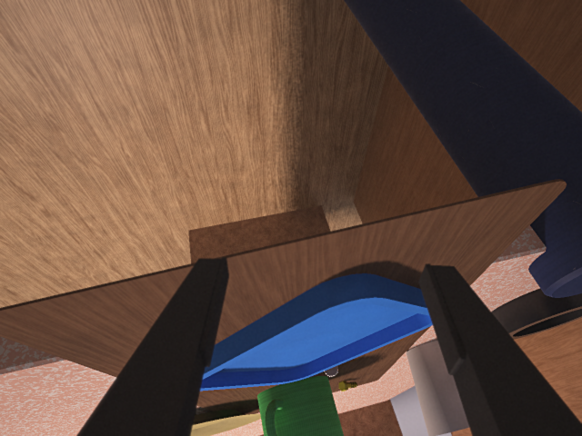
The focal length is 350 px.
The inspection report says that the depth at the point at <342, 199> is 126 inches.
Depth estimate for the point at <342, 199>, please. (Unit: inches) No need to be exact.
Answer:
126 inches
